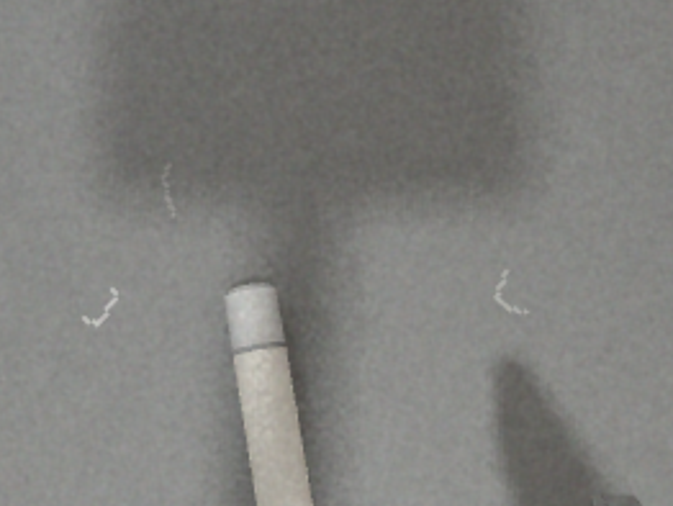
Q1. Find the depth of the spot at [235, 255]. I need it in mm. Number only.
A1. 184

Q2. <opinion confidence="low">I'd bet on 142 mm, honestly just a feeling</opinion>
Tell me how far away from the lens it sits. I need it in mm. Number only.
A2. 184

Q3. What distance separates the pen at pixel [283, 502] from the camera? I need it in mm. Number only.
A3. 168

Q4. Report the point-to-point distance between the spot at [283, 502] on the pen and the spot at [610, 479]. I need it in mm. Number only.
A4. 54

